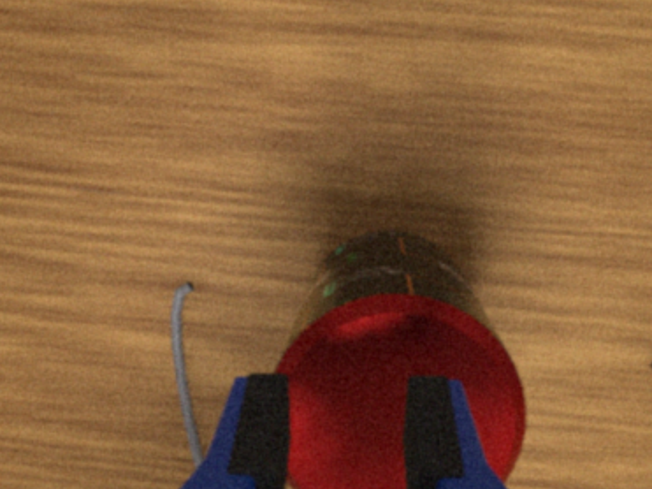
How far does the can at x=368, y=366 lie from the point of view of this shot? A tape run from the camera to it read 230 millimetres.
230 millimetres

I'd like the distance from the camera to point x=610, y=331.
370 millimetres

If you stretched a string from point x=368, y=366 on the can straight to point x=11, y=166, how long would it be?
263 millimetres

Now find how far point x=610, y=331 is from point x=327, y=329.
221 millimetres

